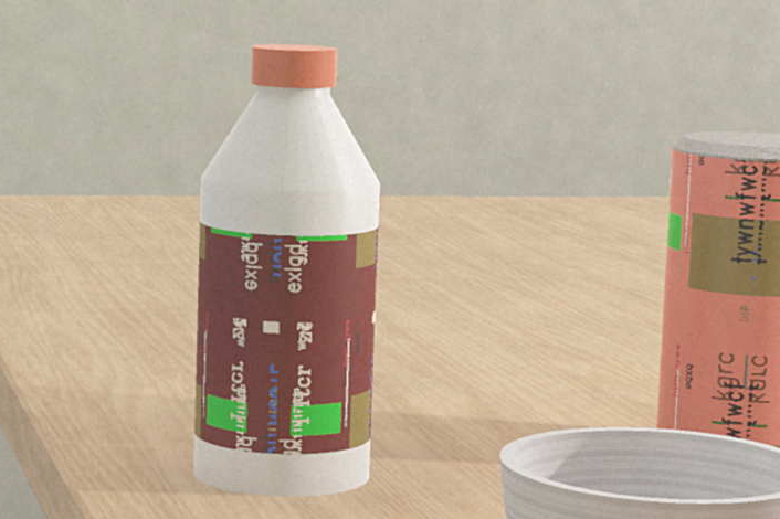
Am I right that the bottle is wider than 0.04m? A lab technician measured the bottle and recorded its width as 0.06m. yes
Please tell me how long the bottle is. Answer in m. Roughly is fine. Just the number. 0.15
